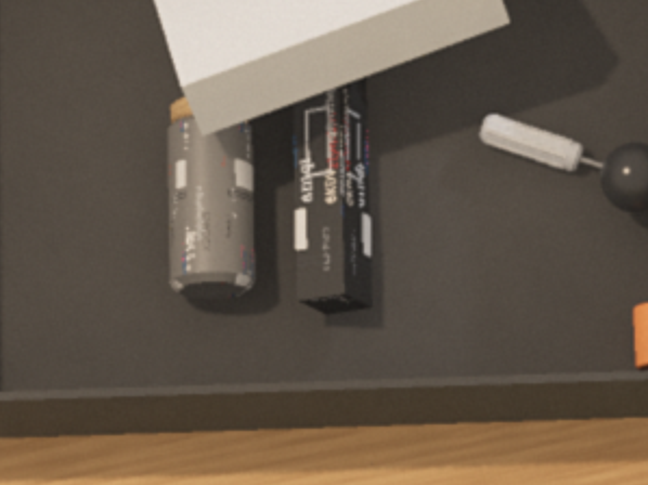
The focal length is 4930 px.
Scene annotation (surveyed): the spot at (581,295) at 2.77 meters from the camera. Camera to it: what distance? 2.77 meters
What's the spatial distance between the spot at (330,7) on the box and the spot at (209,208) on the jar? about 0.13 meters
